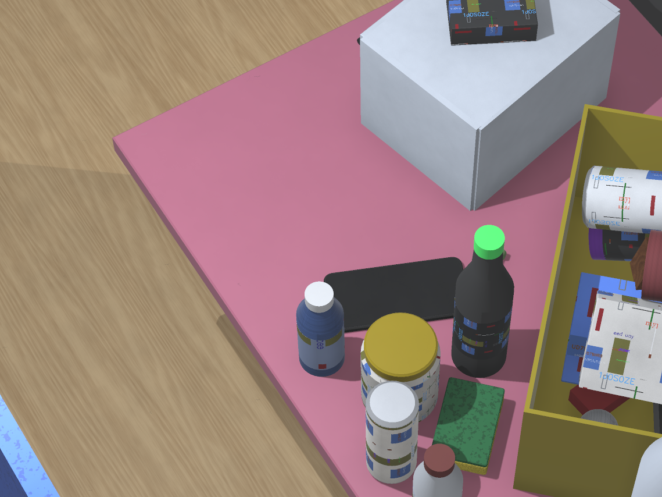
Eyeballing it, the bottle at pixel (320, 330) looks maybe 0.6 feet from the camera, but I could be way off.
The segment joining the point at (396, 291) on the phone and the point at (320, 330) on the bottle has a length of 0.5 feet.
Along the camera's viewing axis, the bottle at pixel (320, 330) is 6.5 feet out.
